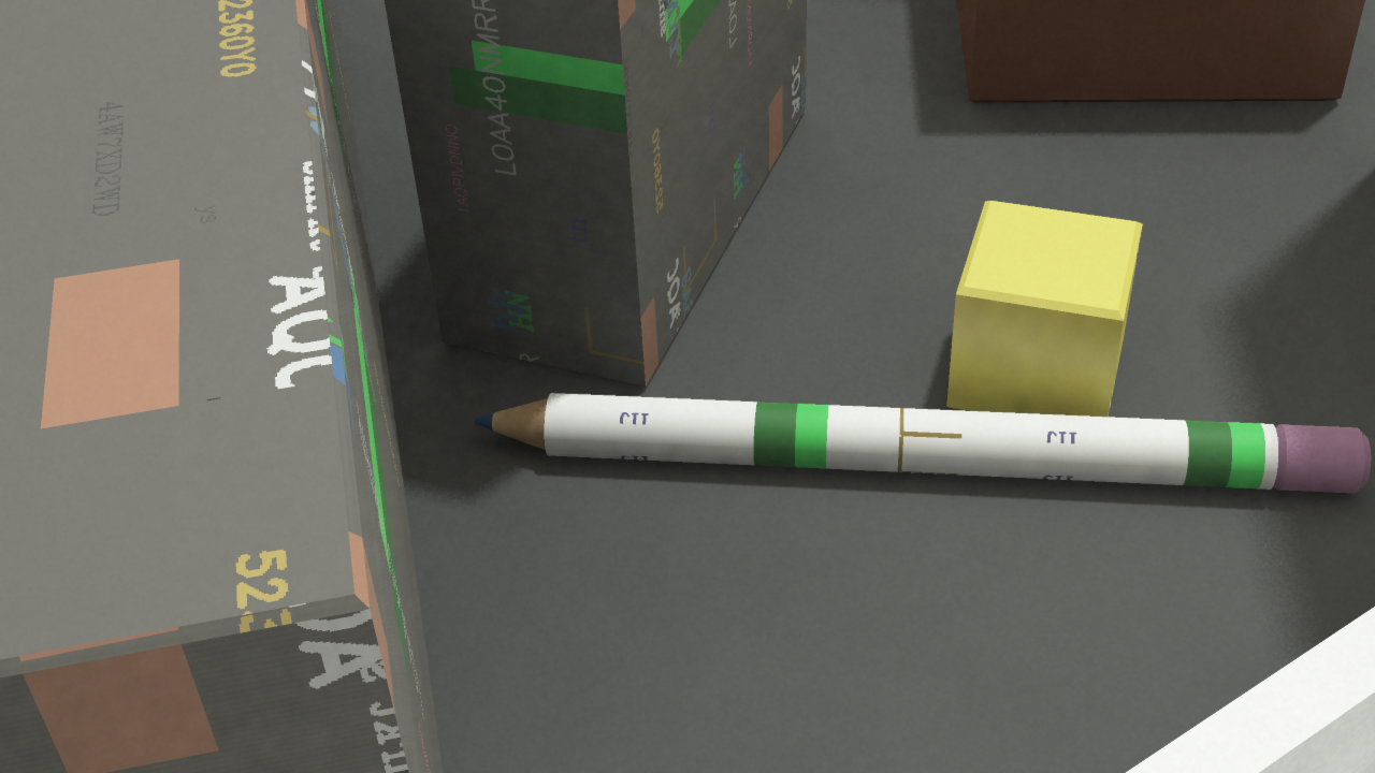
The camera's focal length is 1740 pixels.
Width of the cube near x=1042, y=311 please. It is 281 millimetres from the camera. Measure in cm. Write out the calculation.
Depth = 28.1 cm (your figure)
Edges: (955, 302), (1125, 326)
Size in pixels = √((1125 - 955)² + (326 - 302)²) = 172 px
Actual size = depth · size in pixels / focal length = 28.1 · 172 / 1740 = 2.8 cm
